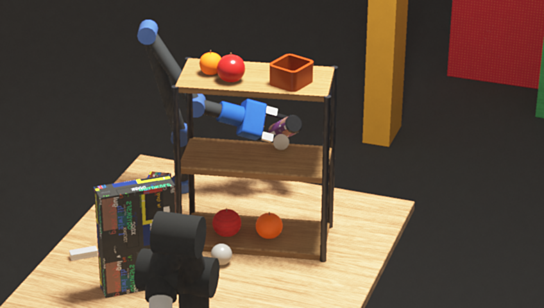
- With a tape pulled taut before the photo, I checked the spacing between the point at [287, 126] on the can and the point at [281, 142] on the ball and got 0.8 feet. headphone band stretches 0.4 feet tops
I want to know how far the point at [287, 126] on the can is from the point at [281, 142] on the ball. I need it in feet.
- 0.8 feet
